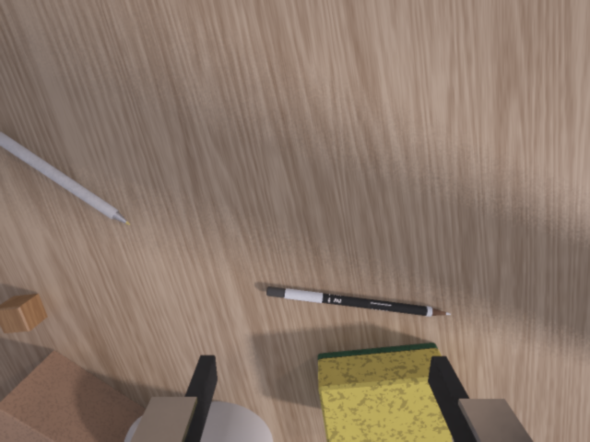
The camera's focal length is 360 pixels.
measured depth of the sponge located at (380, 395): 25 cm
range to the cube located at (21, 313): 27 cm
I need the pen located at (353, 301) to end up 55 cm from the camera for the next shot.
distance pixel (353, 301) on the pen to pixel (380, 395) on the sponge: 7 cm
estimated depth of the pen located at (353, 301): 27 cm
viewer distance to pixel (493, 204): 25 cm
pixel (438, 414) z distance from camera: 26 cm
